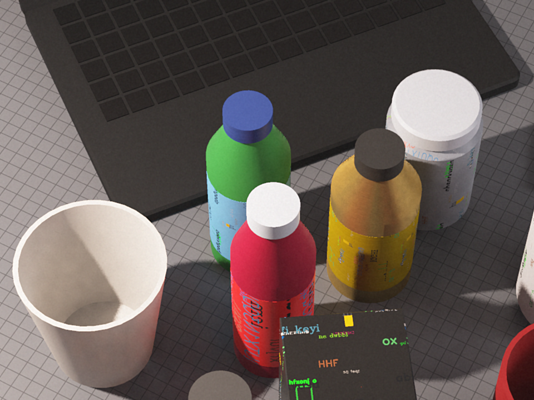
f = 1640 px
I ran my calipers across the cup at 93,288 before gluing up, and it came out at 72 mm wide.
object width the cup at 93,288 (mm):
72
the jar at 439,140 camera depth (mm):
832
